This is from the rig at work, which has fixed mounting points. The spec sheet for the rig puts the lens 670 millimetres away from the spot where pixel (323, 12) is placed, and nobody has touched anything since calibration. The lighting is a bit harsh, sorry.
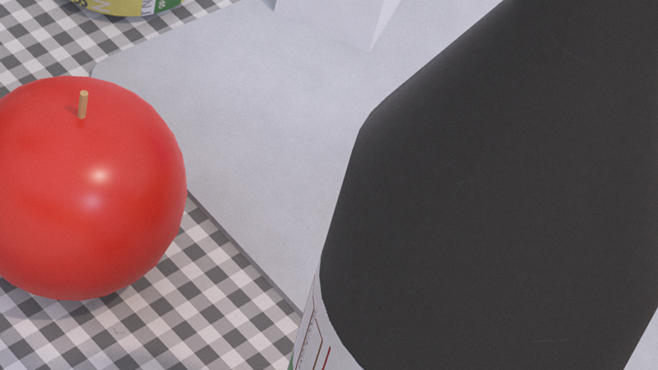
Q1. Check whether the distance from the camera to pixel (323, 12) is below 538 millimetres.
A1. Nope.

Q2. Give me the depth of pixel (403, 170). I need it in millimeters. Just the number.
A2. 355

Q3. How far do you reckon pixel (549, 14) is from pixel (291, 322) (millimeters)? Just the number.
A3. 276

